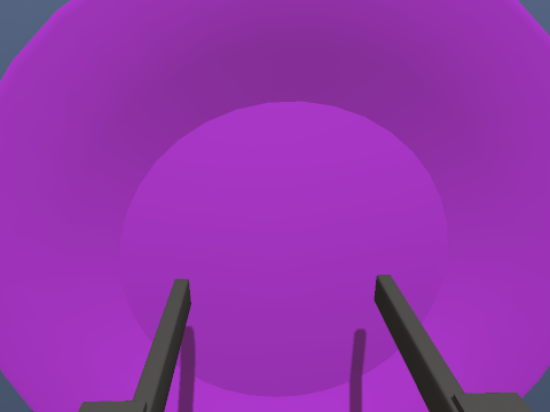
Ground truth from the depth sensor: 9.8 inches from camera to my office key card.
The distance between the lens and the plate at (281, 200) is 6.5 inches.
